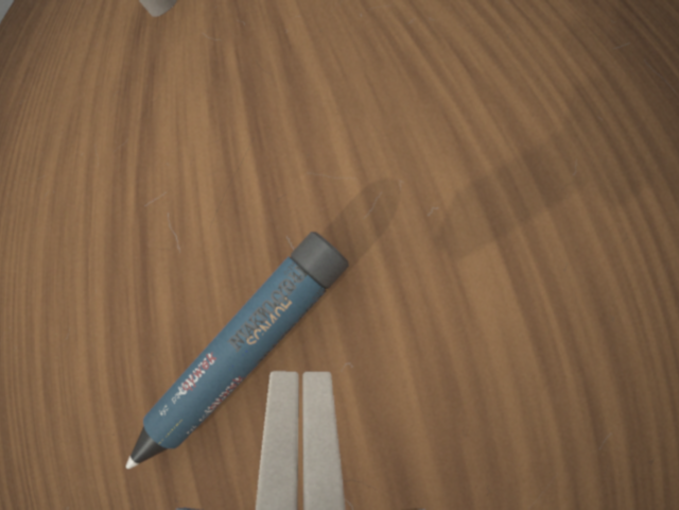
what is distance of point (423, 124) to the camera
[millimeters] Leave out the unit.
134

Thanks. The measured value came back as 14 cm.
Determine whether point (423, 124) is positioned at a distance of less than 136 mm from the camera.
no

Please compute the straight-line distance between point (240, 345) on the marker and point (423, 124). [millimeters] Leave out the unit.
105

